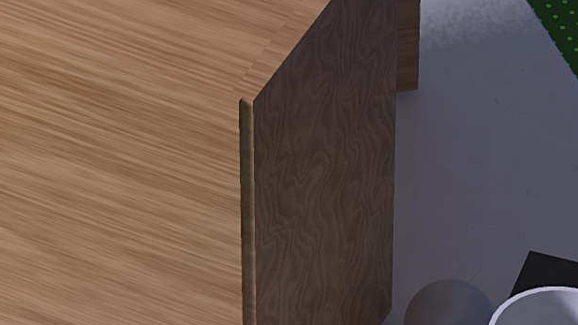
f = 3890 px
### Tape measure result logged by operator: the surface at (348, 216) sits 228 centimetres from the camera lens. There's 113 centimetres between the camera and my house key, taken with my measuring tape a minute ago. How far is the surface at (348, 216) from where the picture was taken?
228 centimetres

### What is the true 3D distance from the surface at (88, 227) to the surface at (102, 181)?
4 centimetres

